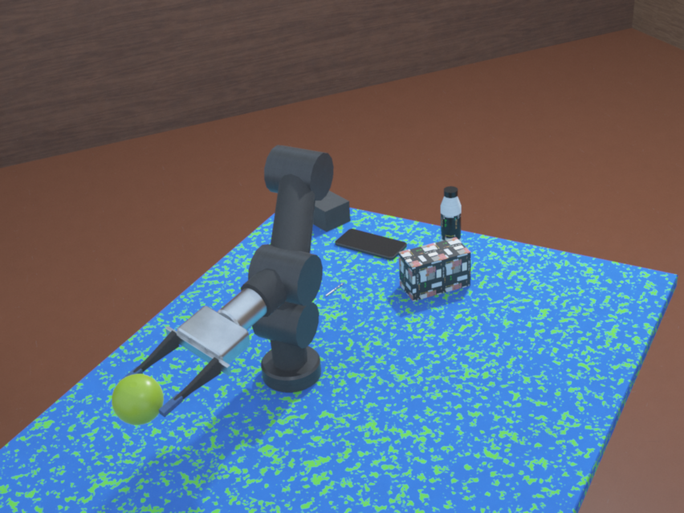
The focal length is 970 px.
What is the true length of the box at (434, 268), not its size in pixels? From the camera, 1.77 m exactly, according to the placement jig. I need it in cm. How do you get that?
Depth = 177.0 cm, as given
Edge pixels: (399, 278), (470, 260)
Size in pixels = √((470 − 399)² + (278 − 260)²) = 73 px
Physical size = depth × size in pixels ÷ focal length = 177.0 × 73 ÷ 970 = 13.3 cm
